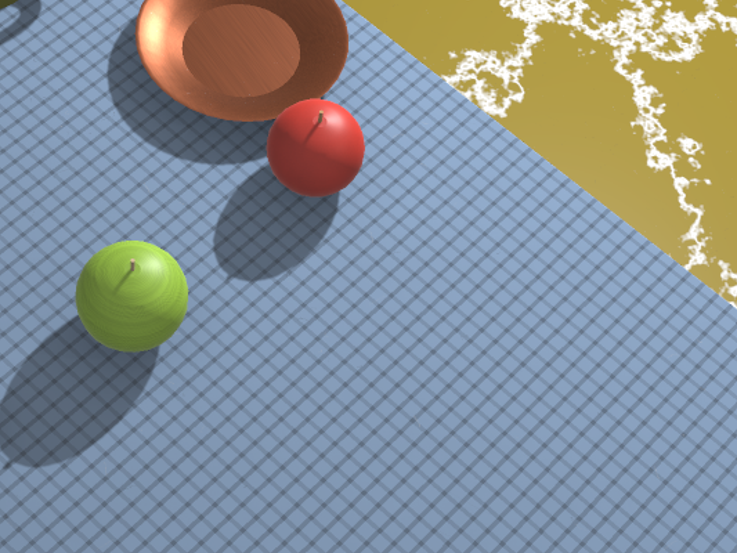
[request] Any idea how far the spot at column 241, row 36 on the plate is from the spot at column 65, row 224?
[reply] My estimate is 193 millimetres.
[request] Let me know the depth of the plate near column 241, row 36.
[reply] About 1244 millimetres.
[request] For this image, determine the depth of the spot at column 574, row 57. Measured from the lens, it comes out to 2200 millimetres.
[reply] 2200 millimetres, going by the figure you gave.
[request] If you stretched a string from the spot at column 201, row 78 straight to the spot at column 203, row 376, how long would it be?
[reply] It comes to 226 millimetres.
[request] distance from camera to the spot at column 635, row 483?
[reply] The camera is 1093 millimetres from the spot at column 635, row 483.
